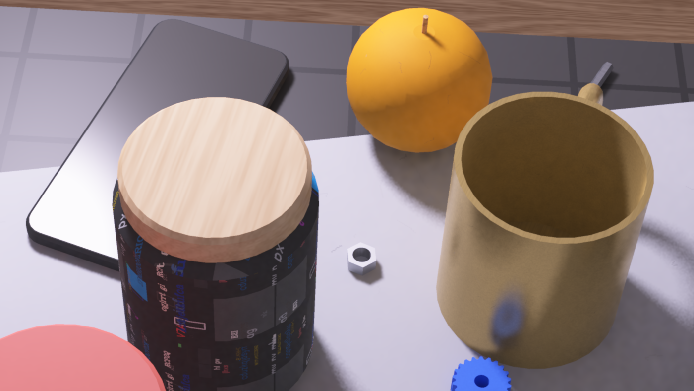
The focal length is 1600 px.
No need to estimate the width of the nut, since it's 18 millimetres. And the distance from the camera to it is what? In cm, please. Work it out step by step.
Actual span ≈ 1.8 cm (from the question)
Endpoints: (347, 260), (375, 257)
Span in pixels = √((375 − 347)² + (260 − 257)²) = 28 px
Distance = focal length × actual span / span in pixels = 1600 × 1.8 / 28 = 102.9 cm
